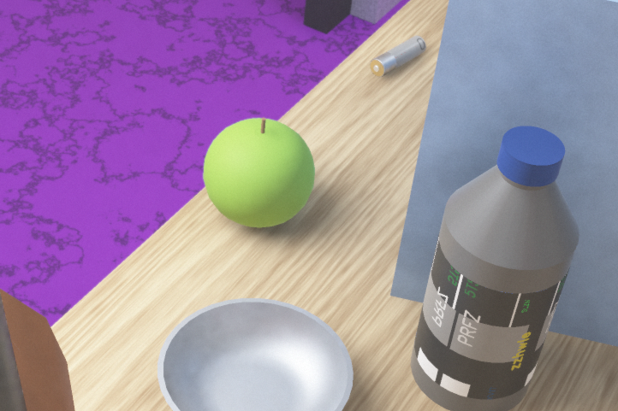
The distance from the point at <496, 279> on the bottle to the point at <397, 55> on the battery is 0.337m.
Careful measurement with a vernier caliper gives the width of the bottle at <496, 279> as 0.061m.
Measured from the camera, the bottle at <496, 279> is 0.519m away.
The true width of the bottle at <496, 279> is 0.061m.
